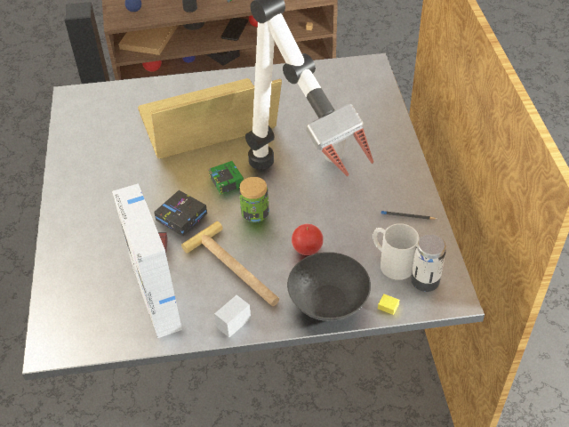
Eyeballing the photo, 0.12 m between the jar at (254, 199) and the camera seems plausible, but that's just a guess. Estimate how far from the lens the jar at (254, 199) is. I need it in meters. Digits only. 1.9
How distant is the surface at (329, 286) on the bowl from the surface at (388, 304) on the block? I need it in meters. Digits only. 0.15
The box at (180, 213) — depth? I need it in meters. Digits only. 1.95
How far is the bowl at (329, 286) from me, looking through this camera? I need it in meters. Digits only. 1.82
